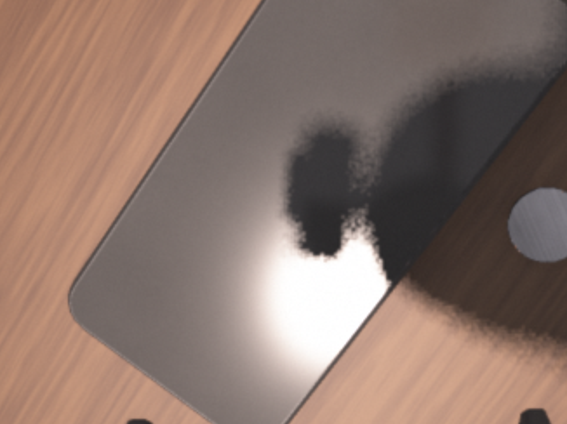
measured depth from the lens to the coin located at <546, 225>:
19.3 centimetres
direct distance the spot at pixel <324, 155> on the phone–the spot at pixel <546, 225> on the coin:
6.4 centimetres
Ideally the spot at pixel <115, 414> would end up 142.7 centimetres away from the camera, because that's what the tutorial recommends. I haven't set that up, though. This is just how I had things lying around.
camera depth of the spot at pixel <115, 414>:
23.9 centimetres
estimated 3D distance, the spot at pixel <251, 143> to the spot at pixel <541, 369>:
10.5 centimetres
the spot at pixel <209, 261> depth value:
21 centimetres
